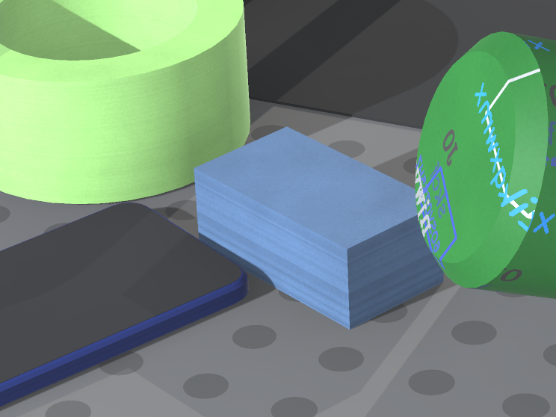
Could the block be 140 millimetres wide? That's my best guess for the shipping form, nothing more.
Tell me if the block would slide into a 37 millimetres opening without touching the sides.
Nope.
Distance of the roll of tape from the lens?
807 millimetres.
